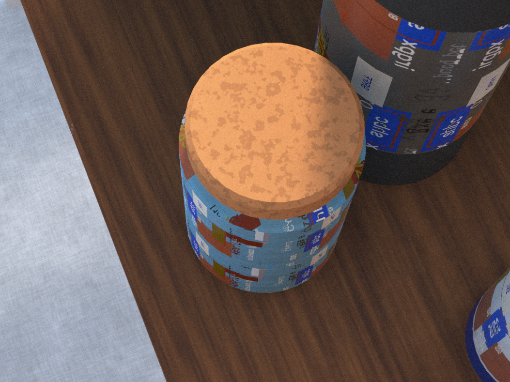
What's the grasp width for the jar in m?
0.065 metres.
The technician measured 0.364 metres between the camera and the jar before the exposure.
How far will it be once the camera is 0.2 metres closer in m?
0.164 metres.
